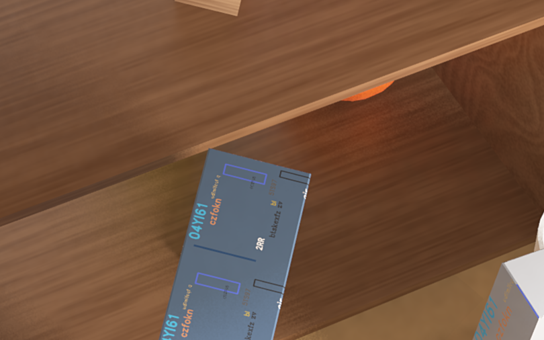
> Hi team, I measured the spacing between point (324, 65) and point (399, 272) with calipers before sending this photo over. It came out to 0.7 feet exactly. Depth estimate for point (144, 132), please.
Approximately 4.3 feet.
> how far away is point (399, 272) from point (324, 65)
0.7 feet.
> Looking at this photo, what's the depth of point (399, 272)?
Approximately 5 feet.
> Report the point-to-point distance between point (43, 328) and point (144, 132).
Approximately 0.7 feet.
